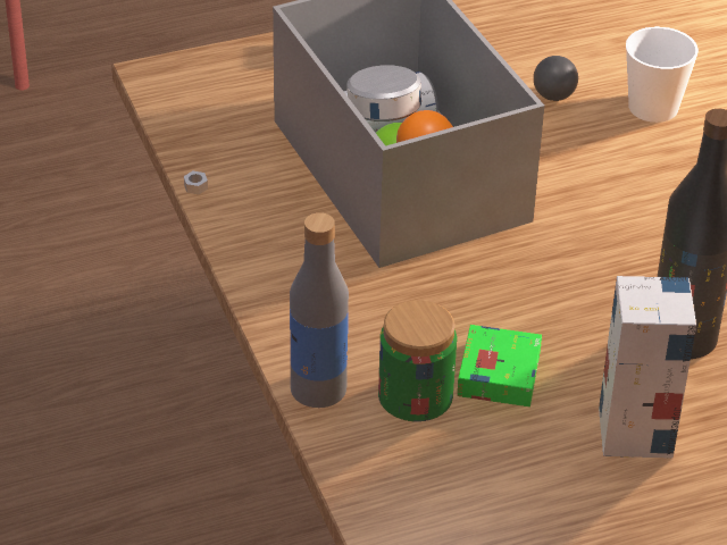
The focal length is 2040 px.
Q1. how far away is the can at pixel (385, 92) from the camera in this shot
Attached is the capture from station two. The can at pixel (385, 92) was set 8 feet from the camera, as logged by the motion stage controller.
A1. You said it's 8 feet.

